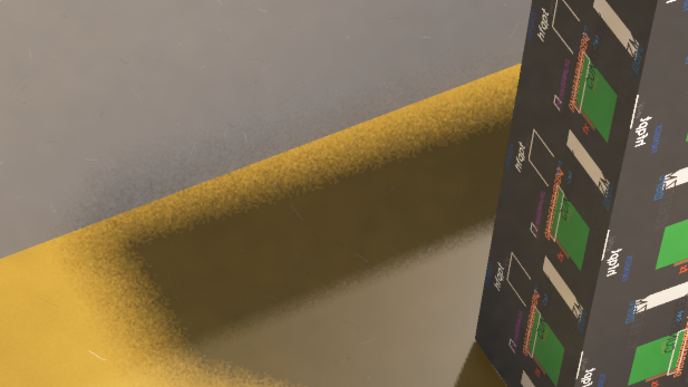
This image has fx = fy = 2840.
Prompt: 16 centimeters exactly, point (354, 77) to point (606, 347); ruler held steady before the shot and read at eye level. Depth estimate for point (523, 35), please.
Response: 101.1 centimeters

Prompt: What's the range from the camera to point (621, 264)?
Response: 83.6 centimeters

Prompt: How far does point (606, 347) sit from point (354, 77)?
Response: 16 centimeters

